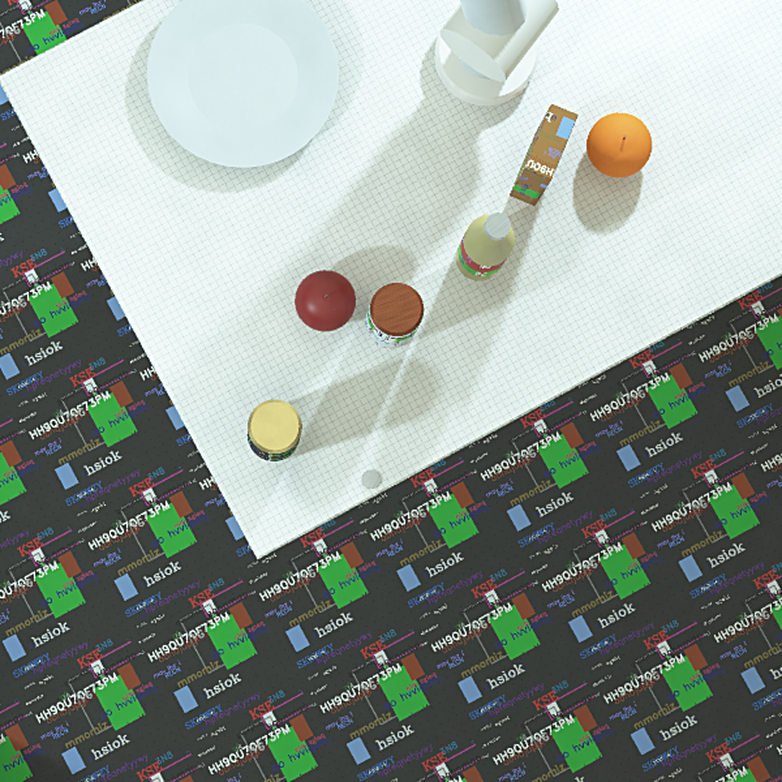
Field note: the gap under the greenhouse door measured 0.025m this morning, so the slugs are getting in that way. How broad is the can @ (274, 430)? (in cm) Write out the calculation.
Depth ≈ 294.2 cm
Edge pixels: (248, 430), (301, 430)
Apparent size = 301 − 248 = 53 px
Focal length ≈ 2440 px
Real size = depth × apparent size / focal length = 294.2 × 53 / 2440 = 6.4 cm
